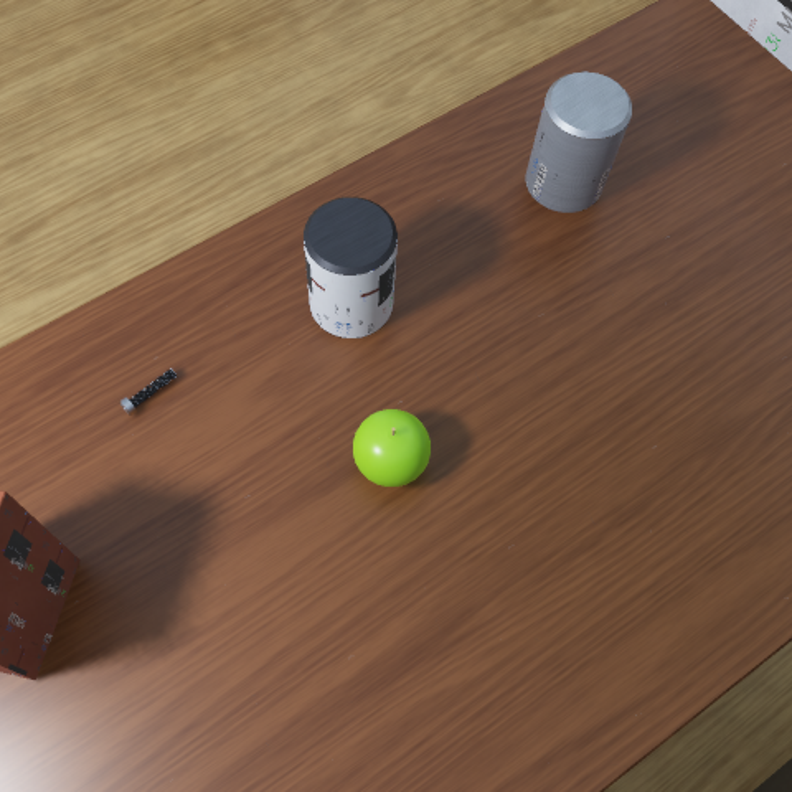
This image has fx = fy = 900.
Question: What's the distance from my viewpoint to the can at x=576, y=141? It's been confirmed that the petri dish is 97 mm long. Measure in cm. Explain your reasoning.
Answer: Real size ≈ 12.4 cm
Endpoints: (553, 210), (599, 74)
Apparent size = √((599 - 553)² + (210 - 74)²) = 144 px
Depth = focal length · real size / apparent size = 900 · 12.4 / 144 = 77.5 cm
